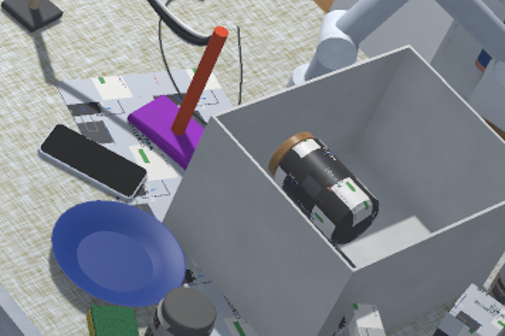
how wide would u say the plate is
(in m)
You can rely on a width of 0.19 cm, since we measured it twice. It looks closer to 0.19 m, so I'd double-check that 0.19 cm.
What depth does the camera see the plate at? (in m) Around 2.82 m.
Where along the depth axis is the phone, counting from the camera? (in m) Around 2.92 m.
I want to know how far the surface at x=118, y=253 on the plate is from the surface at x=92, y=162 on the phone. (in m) Around 0.17 m.
